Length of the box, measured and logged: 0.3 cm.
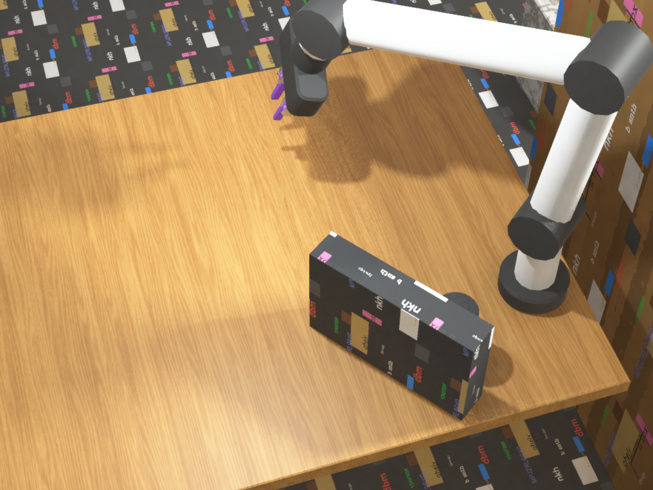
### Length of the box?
It looks closer to 0.3 metres, so I'd double-check that 0.3 cm.

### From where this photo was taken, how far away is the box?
1.76 metres

